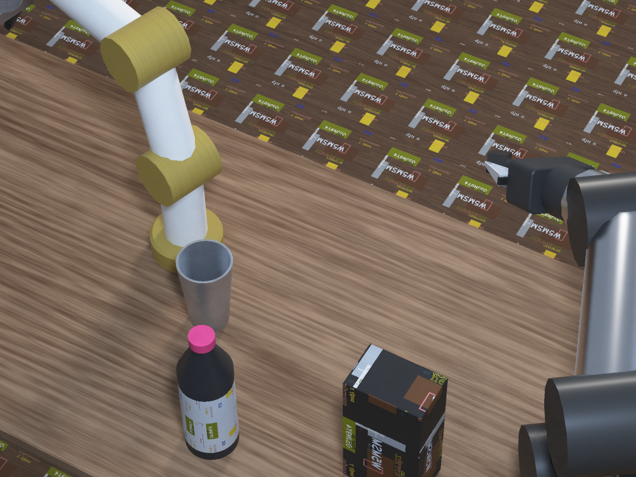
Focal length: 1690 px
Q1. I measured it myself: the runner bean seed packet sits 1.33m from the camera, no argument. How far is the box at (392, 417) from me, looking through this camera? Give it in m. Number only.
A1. 1.83

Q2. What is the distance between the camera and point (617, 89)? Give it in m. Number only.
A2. 3.72

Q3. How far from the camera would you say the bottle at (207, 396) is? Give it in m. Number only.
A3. 1.89

